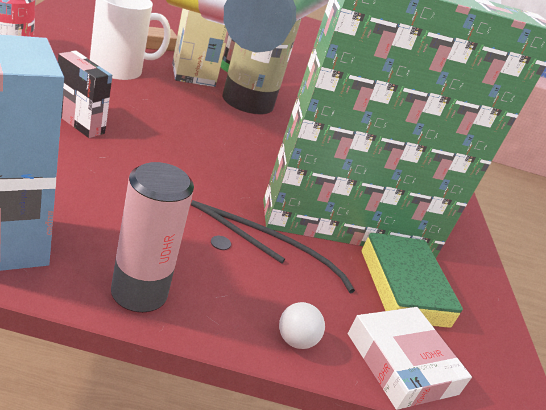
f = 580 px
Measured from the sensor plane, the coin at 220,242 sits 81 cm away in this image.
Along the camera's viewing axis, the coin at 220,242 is 81 cm out.
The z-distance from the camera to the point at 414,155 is 81.4 cm.
